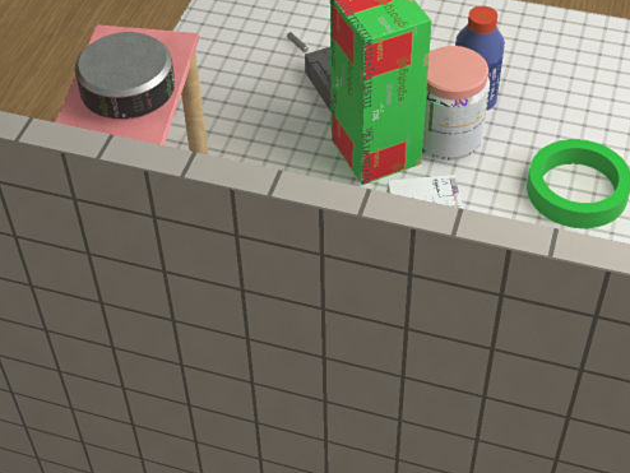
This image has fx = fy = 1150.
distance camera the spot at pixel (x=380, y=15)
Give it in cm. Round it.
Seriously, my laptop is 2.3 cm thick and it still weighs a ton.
107
